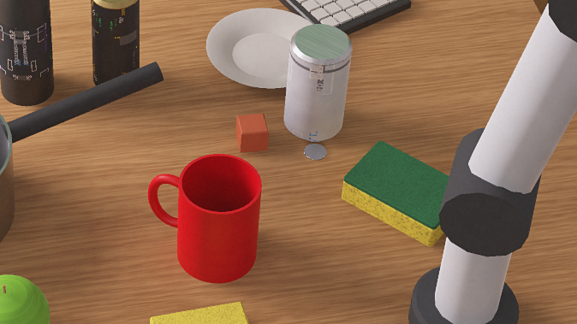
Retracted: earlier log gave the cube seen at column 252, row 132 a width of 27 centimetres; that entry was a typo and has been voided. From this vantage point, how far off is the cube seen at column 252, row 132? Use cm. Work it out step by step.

Physical span ≈ 3.4 cm
Edge pixels: (236, 134), (268, 131)
Span in the image = √((268 − 236)² + (134 − 131)²) = 32 px
Focal length ≈ 1500 px
Depth = focal length × physical span ÷ span in the image = 1500 × 3.4 ÷ 32 = 159.4 cm
